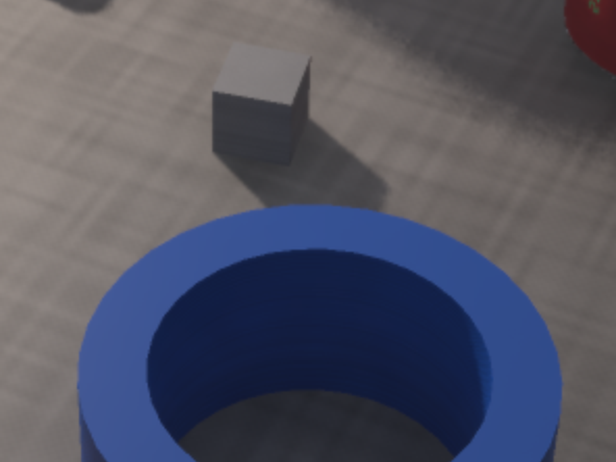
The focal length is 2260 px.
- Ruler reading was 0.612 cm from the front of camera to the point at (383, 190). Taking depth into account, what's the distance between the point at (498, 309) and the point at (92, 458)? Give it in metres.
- Roughly 0.098 m.
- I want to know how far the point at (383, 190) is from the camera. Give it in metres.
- It looks closer to 0.612 m, so I'd double-check that 0.612 cm.
